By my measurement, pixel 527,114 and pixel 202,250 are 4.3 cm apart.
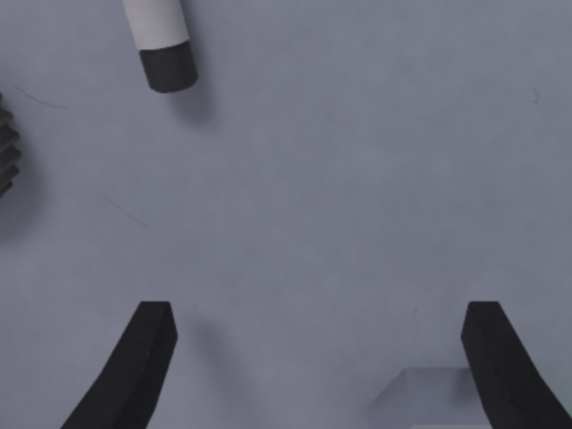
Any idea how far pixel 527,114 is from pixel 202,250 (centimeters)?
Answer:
Going straight from pixel 527,114 to pixel 202,250 covers 4.3 cm.
